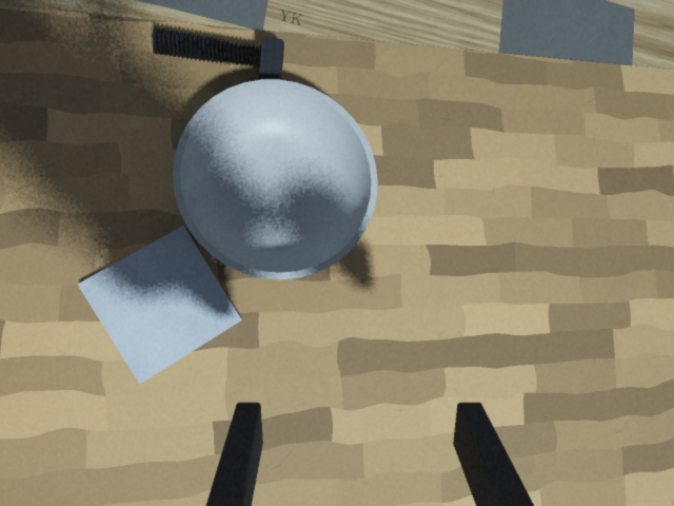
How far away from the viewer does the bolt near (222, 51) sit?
I'd estimate 8 in.
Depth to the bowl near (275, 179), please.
It's 8.4 in away.
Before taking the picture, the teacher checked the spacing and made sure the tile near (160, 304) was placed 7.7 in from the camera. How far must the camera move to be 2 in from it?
That would be 5.7 in.
